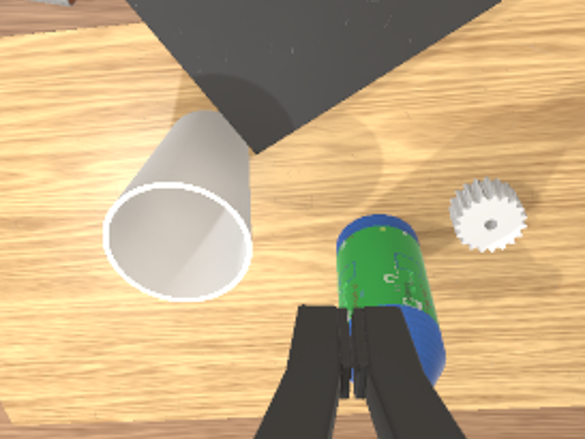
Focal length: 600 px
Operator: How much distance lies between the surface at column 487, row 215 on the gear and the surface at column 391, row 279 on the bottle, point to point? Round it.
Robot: 9 cm
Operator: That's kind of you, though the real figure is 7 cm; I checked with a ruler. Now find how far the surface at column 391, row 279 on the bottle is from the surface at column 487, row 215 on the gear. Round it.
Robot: 7 cm
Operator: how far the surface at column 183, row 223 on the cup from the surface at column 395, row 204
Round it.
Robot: 13 cm
